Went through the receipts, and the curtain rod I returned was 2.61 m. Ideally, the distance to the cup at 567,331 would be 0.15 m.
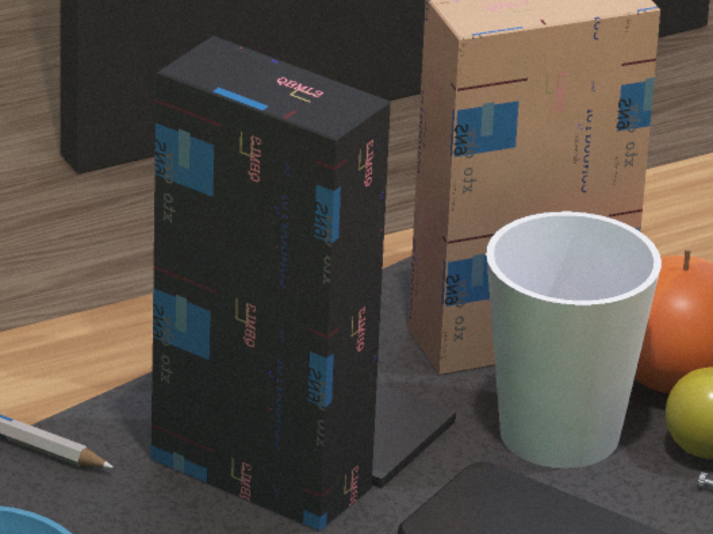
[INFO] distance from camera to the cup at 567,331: 1.74 m.
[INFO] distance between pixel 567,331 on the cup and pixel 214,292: 0.15 m.
